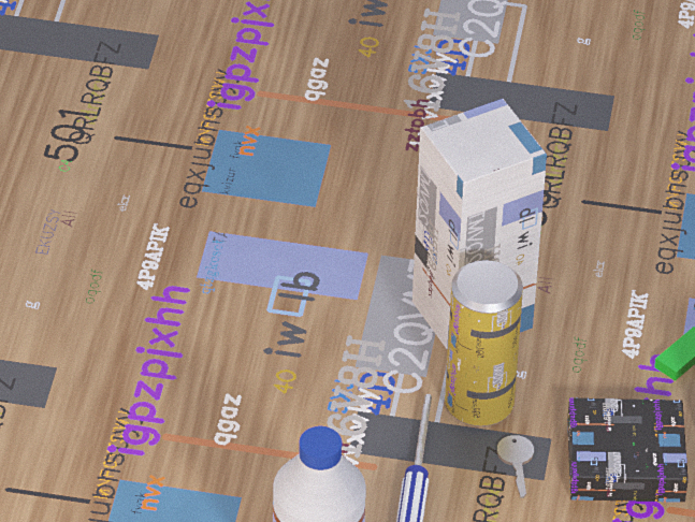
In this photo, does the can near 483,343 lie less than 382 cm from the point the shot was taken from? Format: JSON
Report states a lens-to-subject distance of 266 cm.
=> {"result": true}
